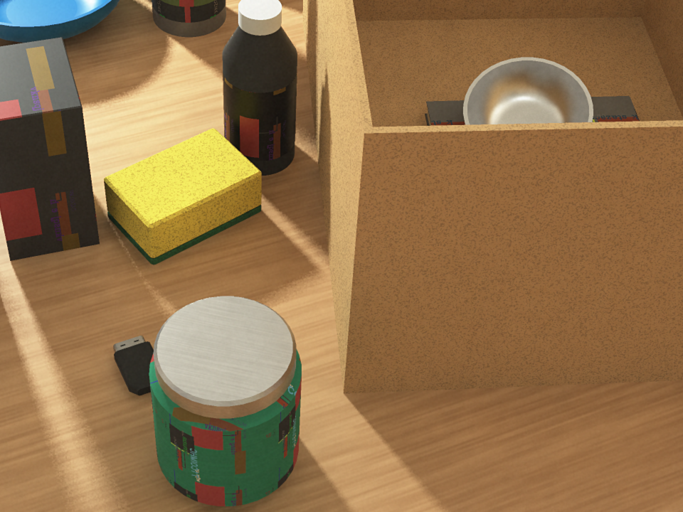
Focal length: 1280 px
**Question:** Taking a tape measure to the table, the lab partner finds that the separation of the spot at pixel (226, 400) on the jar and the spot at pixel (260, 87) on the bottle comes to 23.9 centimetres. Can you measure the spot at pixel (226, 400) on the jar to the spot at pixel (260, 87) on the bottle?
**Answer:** 23.9 centimetres

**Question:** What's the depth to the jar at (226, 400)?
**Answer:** 57.3 centimetres

